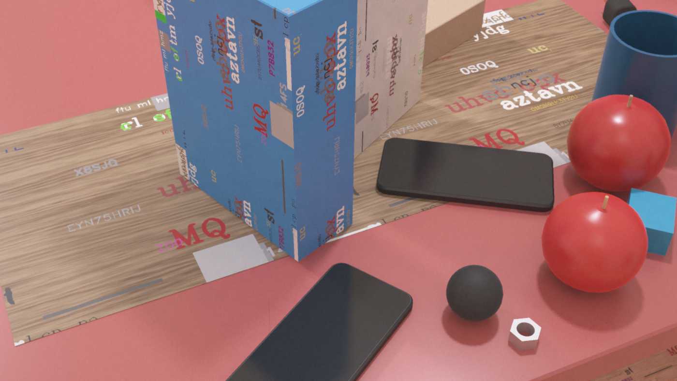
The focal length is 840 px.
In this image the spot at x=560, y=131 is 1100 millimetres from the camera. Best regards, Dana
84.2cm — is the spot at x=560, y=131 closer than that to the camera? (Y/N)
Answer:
N.
